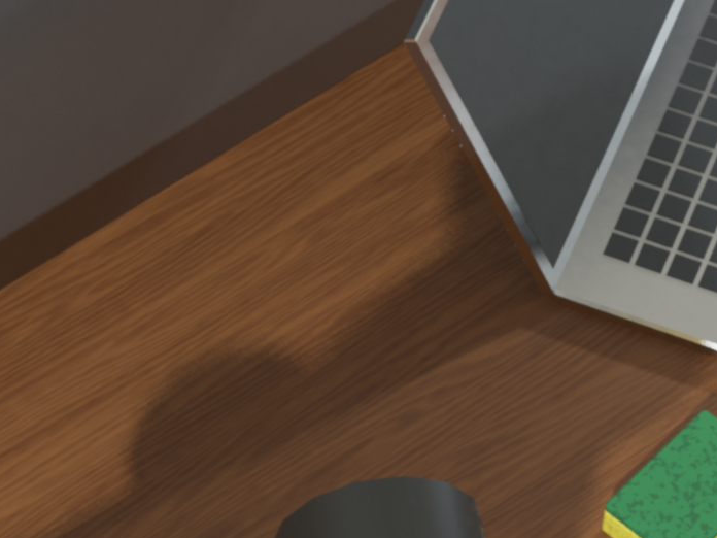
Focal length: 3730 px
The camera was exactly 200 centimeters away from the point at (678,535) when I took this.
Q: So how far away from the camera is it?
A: 200 centimeters
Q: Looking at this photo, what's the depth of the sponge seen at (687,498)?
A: 201 centimeters
